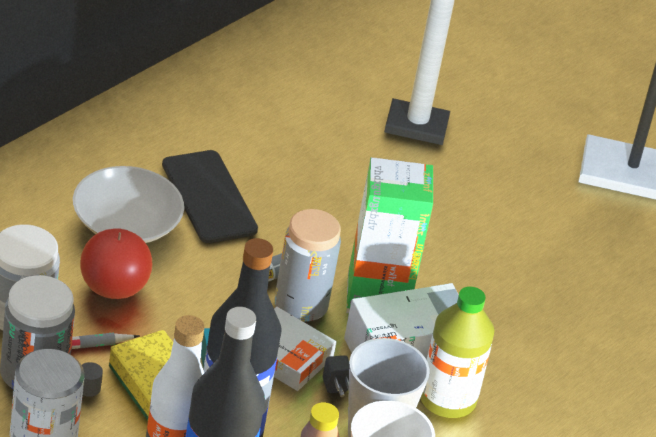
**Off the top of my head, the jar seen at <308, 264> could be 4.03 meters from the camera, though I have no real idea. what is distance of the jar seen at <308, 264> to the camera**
approx. 3.16 meters

